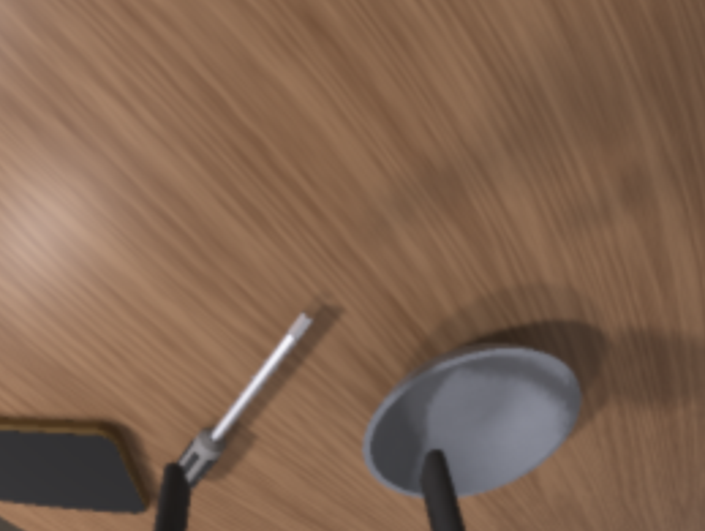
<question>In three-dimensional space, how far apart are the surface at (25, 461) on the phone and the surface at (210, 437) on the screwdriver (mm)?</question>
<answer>108</answer>
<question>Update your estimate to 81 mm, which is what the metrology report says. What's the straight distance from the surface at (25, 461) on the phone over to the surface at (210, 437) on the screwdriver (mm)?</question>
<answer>81</answer>
